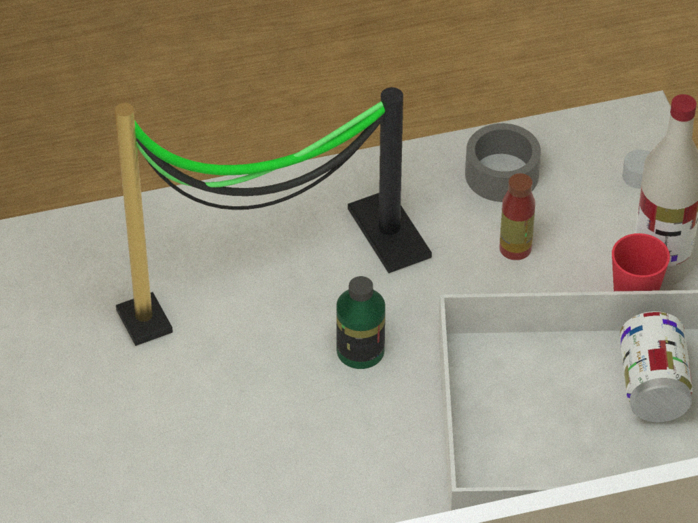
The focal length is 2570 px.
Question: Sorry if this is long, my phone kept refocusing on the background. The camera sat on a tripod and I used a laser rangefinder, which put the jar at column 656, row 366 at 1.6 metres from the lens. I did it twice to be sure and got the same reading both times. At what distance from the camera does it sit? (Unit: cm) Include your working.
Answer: Depth = 160.0 cm (given)
So the depth is 160.0 cm.
